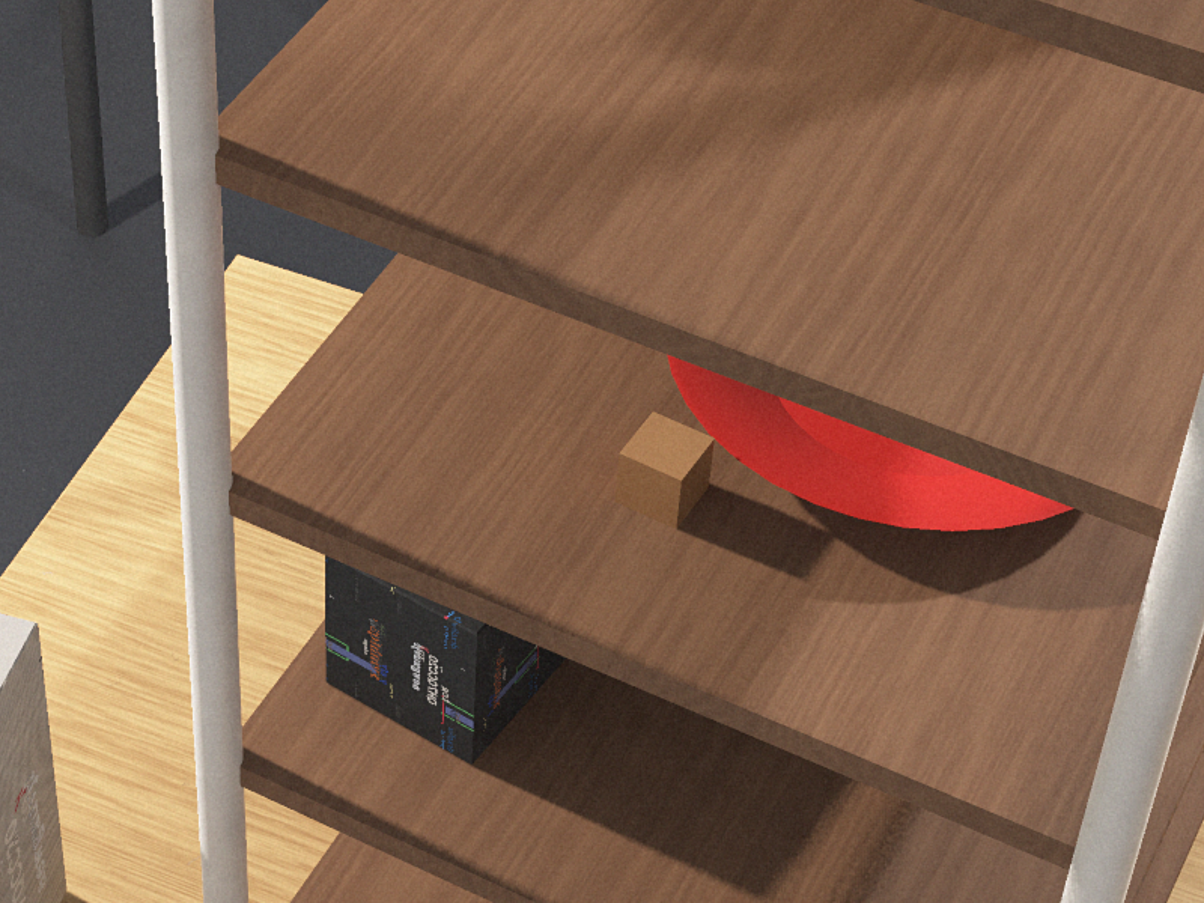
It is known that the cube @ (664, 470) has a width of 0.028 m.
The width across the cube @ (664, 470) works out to 0.028 m.
